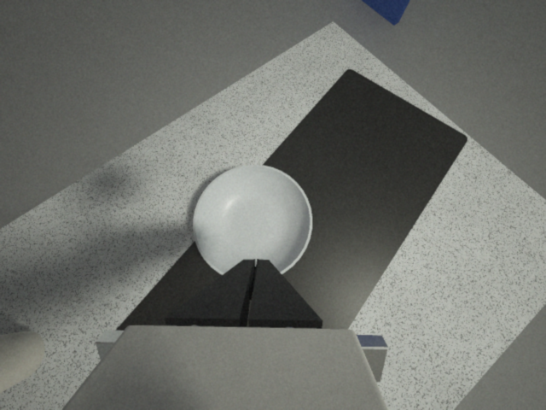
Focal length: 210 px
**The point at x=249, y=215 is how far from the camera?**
approximately 0.325 m

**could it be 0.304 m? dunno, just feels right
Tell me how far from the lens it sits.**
approximately 0.325 m

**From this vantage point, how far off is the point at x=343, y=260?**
approximately 0.31 m

